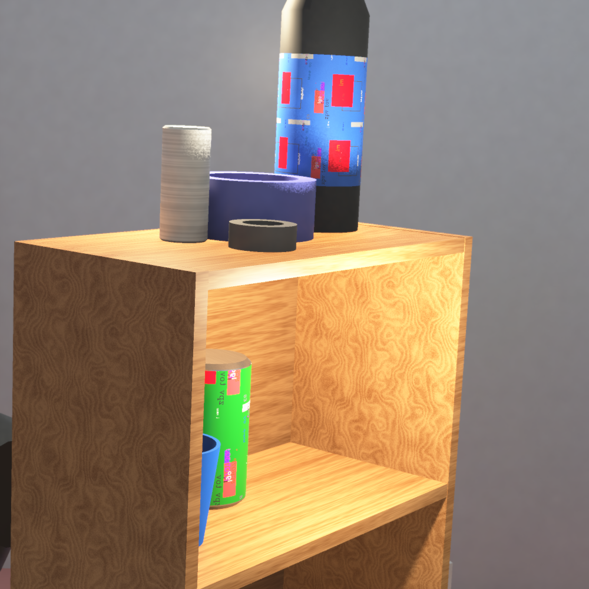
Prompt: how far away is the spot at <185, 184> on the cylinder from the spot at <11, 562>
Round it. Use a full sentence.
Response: The straight-line distance between the spot at <185, 184> on the cylinder and the spot at <11, 562> is 32 cm.

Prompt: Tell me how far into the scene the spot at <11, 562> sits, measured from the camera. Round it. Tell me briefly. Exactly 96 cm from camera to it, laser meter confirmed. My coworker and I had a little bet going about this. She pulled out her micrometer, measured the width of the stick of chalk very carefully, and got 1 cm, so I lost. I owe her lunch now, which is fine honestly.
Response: The scene depth at the spot at <11, 562> is 96 cm.

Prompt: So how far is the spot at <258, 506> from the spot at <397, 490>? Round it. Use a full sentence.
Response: The spot at <258, 506> and the spot at <397, 490> are 13 cm apart.

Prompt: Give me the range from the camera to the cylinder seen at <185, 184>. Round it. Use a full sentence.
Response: The z-distance from the camera to the cylinder seen at <185, 184> is 95 cm.

